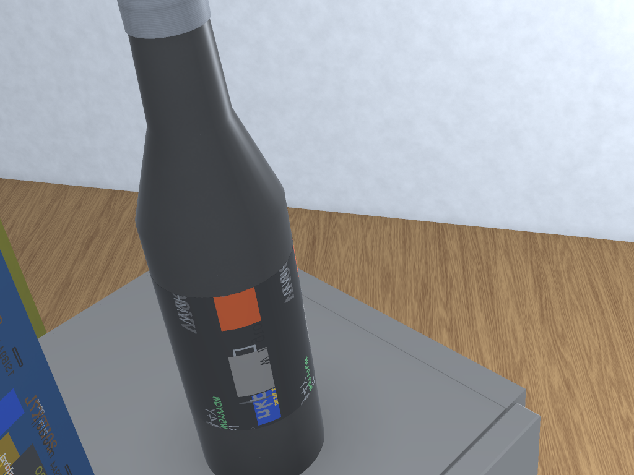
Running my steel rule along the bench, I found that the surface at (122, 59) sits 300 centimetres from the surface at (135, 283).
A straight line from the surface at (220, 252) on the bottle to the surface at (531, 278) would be 276.2 centimetres long.
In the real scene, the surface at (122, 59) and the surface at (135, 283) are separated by 300 centimetres, point to point.
